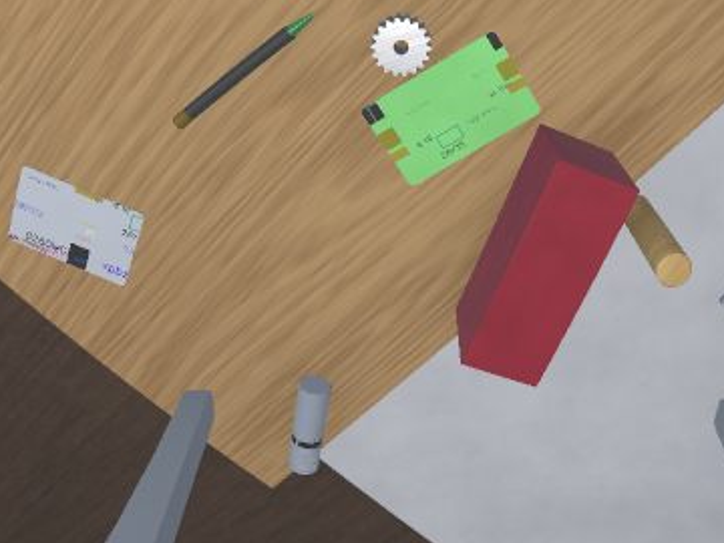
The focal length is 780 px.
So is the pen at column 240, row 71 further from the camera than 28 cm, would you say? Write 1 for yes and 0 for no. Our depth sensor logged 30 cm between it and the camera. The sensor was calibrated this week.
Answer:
1.
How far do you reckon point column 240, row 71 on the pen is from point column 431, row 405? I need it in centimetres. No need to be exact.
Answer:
~18 cm.
